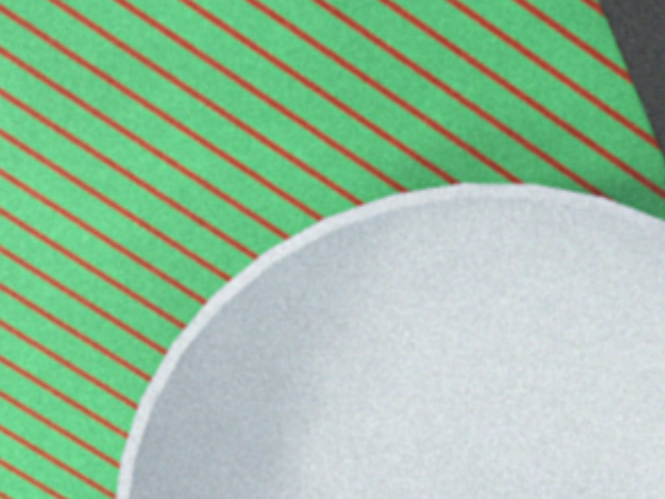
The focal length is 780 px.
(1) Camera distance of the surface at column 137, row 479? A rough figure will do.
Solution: Approx. 20 cm
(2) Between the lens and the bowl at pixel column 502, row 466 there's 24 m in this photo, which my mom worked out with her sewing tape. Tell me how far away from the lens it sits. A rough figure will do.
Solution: That 24 m doesn't fit this picture. I'd estimate 24 cm.
